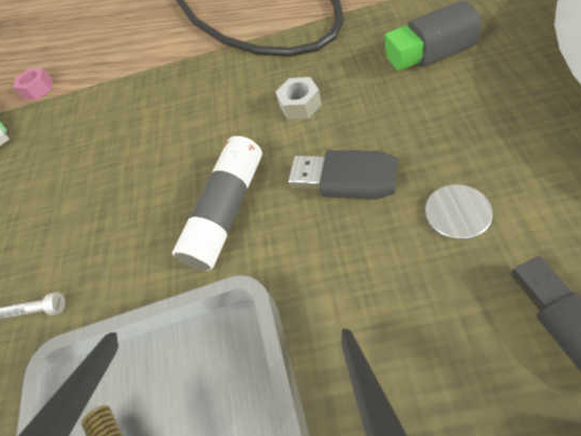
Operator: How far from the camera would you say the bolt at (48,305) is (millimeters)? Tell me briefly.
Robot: Close to 140 mm.
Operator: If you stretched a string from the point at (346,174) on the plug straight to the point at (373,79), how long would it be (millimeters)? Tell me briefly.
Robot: About 57 mm apart.
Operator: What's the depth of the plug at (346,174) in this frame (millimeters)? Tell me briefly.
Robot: Close to 141 mm.
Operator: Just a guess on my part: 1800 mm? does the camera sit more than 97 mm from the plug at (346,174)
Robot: Yep.
